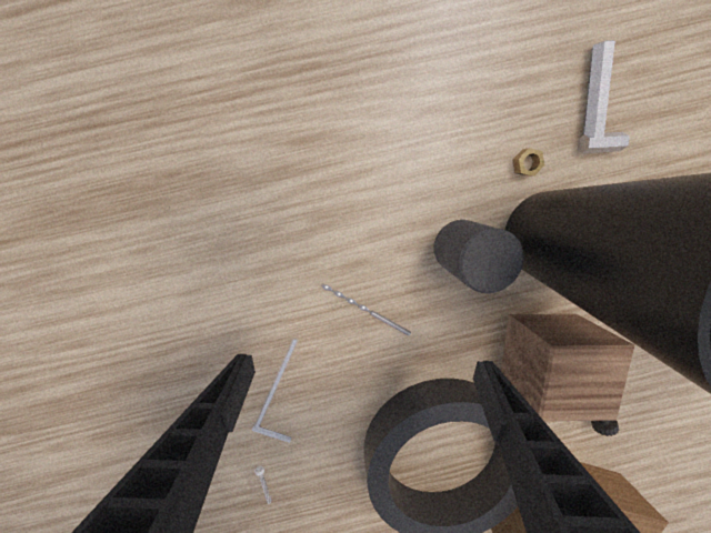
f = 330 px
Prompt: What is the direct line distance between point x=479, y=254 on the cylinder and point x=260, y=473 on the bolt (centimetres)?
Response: roughly 18.9cm

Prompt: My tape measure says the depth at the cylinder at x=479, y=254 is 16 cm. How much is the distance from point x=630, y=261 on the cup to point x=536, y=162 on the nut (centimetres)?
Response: I get 10.3cm.

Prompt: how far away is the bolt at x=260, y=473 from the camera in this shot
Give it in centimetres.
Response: The depth is 22.9cm.

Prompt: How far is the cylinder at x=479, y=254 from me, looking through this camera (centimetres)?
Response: The stated value is 16cm.

